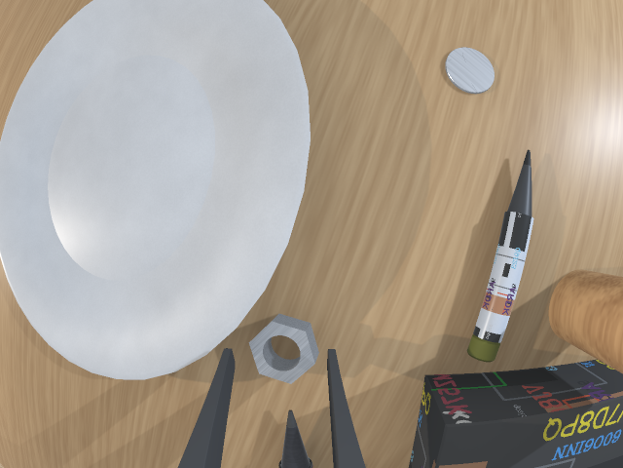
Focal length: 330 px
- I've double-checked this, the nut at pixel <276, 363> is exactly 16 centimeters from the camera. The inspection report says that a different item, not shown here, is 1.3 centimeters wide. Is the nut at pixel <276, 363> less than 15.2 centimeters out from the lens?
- No
